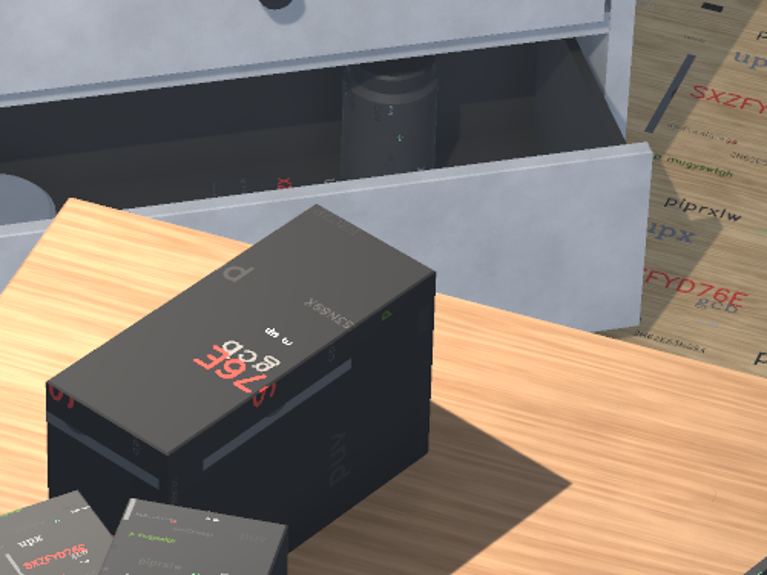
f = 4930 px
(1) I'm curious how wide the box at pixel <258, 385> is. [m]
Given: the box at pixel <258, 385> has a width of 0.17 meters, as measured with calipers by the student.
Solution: 0.17
